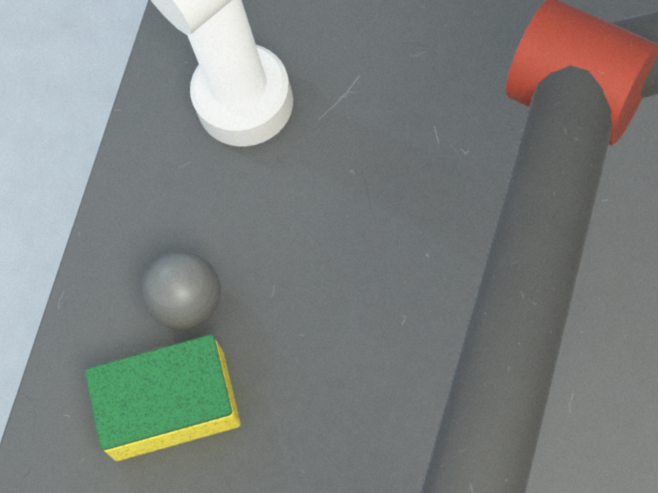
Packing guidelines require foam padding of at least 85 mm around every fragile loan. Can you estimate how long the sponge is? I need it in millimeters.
97
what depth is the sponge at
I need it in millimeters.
972
